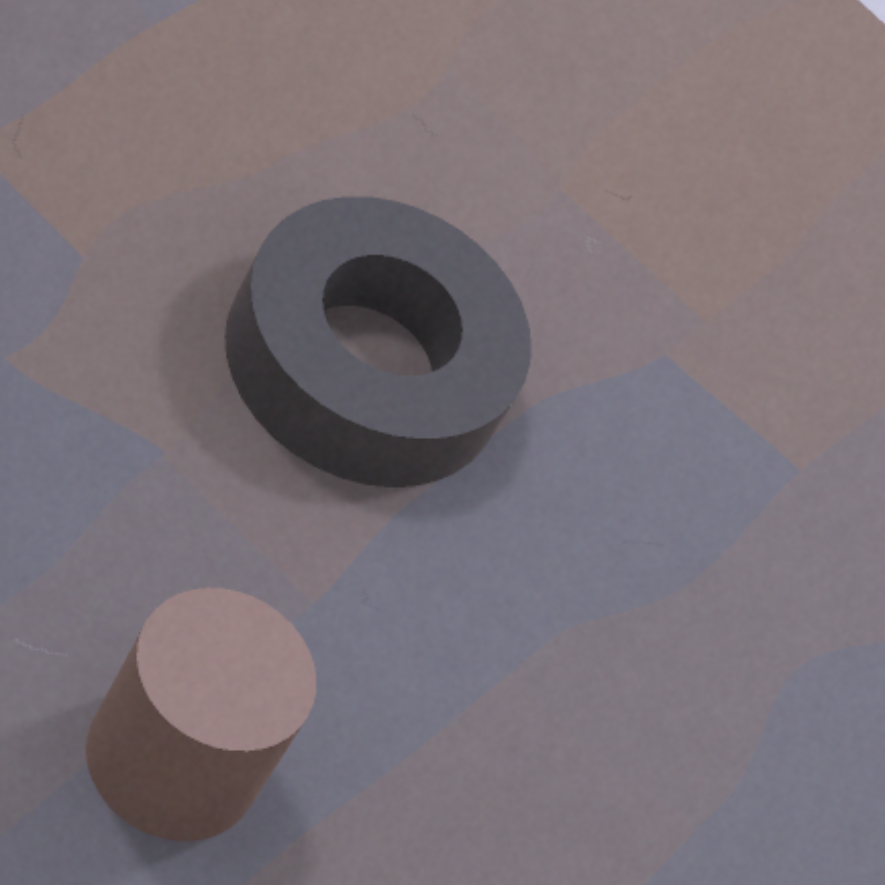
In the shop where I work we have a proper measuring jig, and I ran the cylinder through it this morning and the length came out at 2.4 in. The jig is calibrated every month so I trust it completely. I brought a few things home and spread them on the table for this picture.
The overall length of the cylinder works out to 2.4 in.
